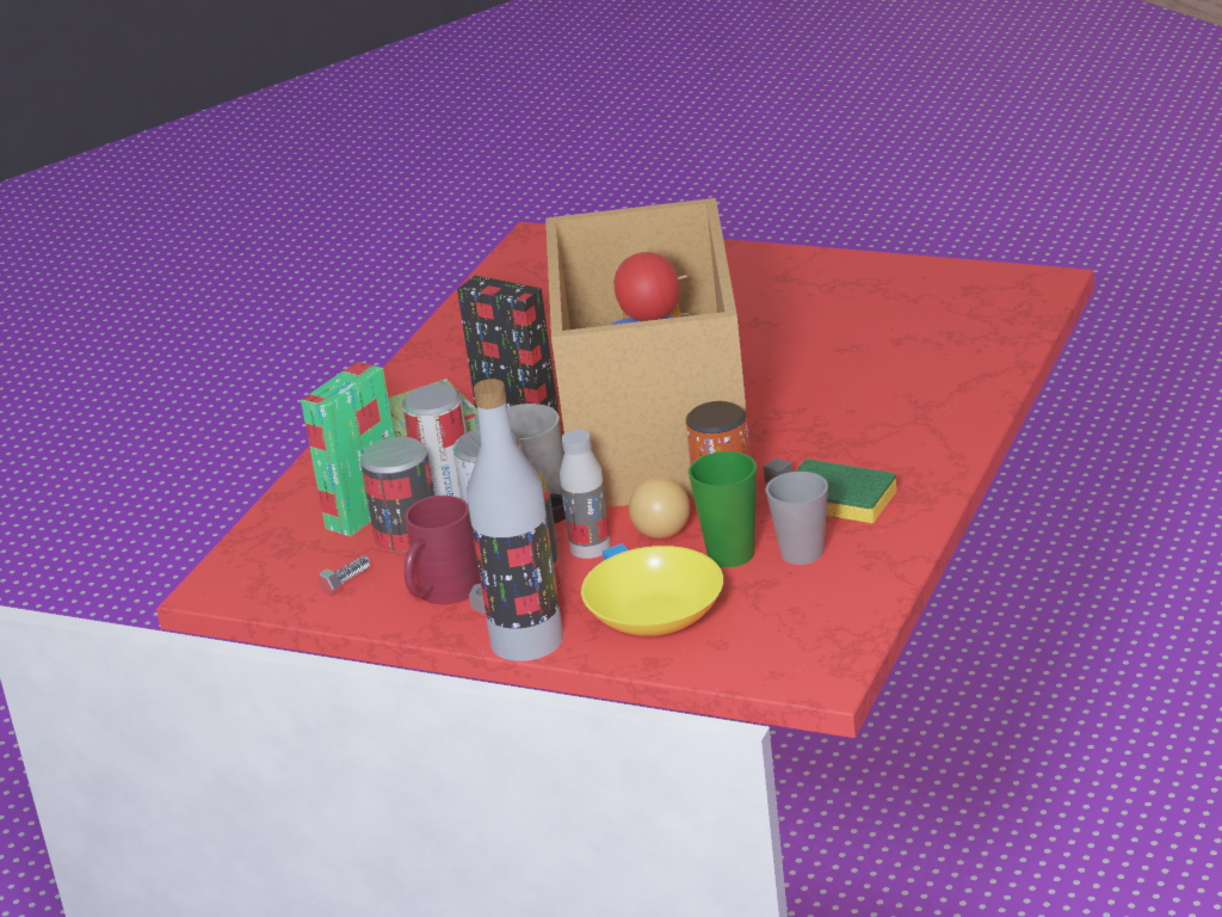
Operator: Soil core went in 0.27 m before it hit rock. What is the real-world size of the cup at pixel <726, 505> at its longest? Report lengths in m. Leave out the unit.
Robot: 0.12
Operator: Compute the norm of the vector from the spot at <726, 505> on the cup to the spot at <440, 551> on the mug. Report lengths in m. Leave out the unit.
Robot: 0.3
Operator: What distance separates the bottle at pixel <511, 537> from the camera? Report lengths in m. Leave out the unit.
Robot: 2.66
